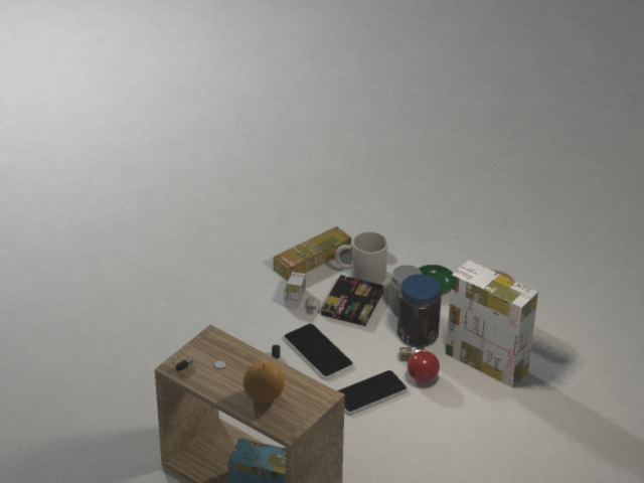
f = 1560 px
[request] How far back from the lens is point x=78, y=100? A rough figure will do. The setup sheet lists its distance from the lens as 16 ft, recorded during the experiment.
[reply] 16 ft.
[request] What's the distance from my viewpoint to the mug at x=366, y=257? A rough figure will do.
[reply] 14 ft.
